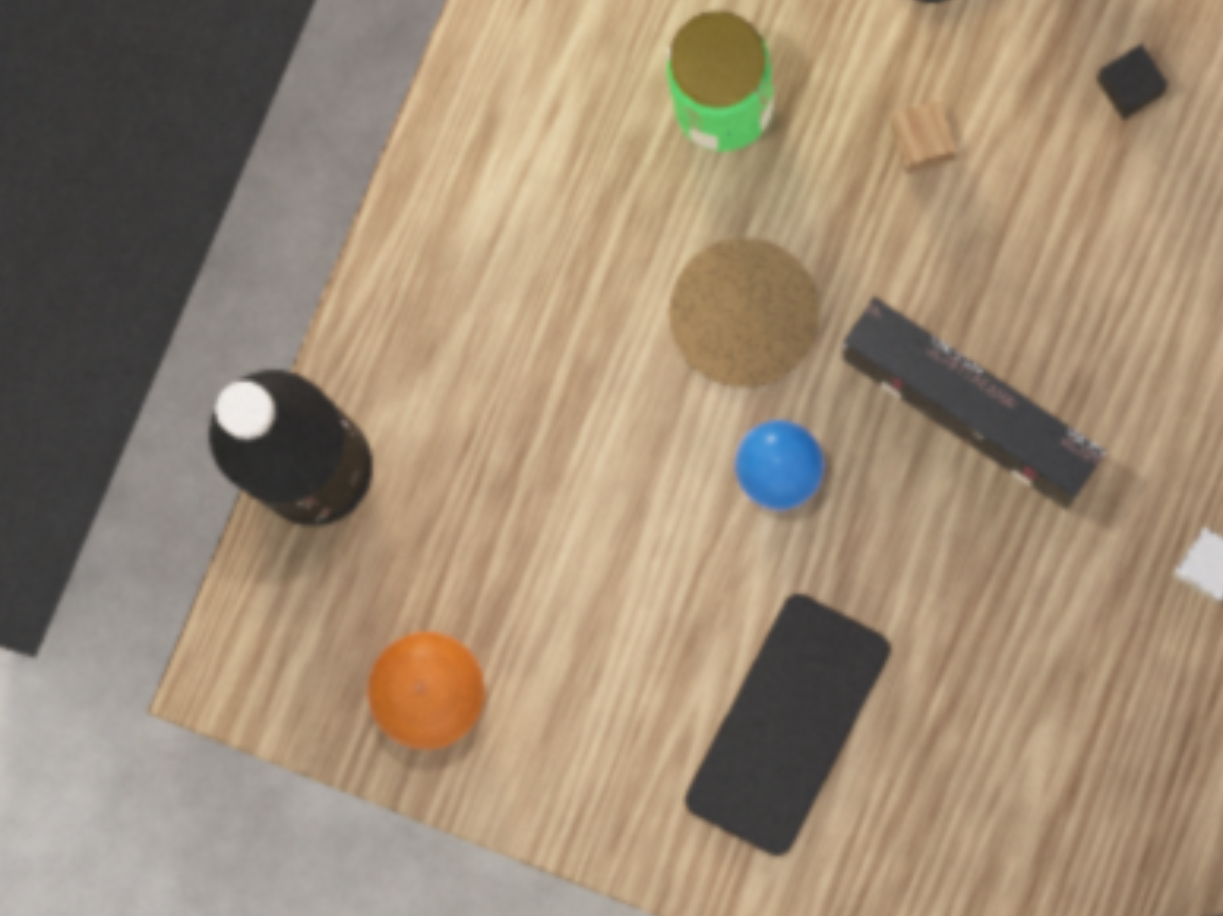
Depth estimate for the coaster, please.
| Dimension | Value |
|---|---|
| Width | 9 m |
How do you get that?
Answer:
9 m can't be right, so I'll go by the picture.
Physical size ~ 9.4 cm
Opposite edges: (671, 312), (816, 312)
Apparent size = 816 - 671 = 145 px
Focal length ~ 3810 px
Depth = focal length * physical size / apparent size = 3810 * 9.4 / 145 = 247.0 cm
